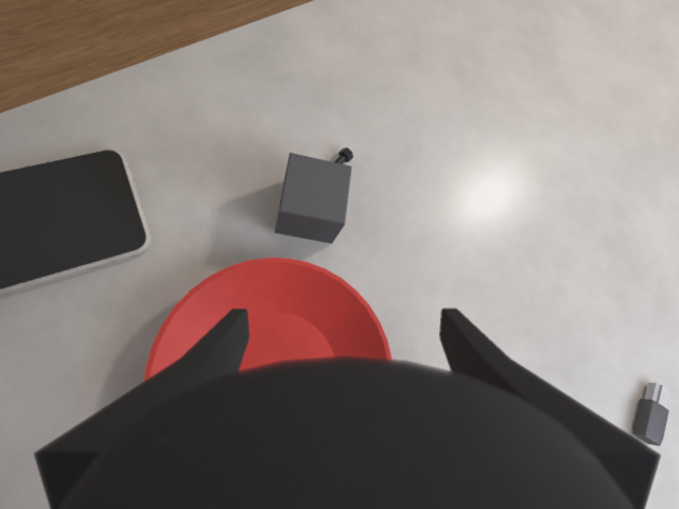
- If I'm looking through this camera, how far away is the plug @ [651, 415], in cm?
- 29.2 cm
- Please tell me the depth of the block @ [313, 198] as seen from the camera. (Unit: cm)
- 24.8 cm
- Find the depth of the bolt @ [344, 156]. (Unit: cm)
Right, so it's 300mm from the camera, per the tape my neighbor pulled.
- 30 cm
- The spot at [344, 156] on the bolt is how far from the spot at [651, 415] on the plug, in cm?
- 29.4 cm
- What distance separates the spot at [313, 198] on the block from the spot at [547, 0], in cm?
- 36.6 cm
